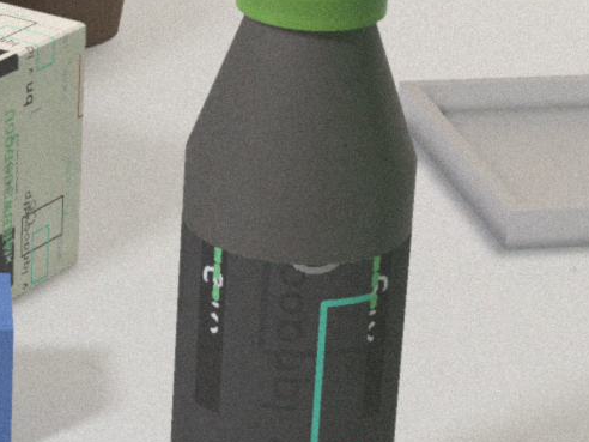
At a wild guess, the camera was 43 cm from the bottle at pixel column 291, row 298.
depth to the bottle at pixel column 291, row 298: 58.2 cm
